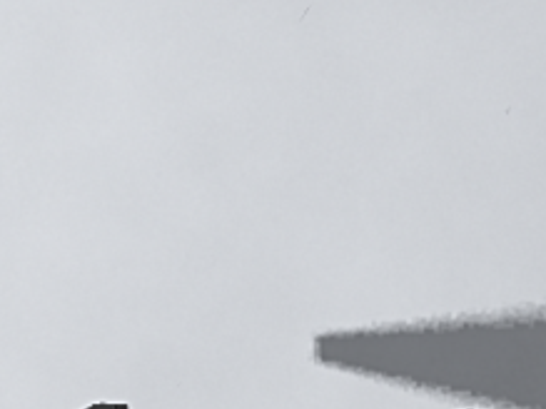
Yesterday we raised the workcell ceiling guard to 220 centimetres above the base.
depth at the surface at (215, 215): 22 centimetres
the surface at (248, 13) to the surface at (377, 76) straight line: 4 centimetres
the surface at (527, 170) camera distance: 22 centimetres
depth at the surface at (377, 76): 22 centimetres
